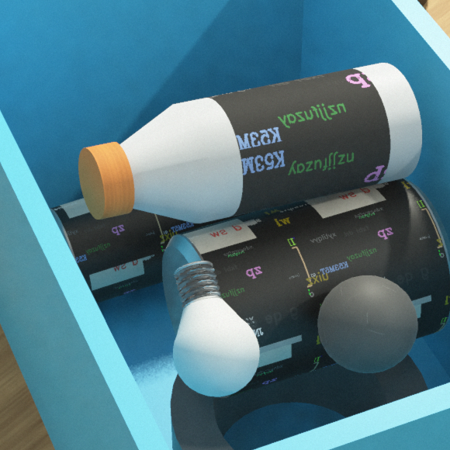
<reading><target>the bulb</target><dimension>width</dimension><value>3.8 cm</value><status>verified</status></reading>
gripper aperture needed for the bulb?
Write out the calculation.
True size: about 3.8 cm (your figure)
Answer: 3.8 cm
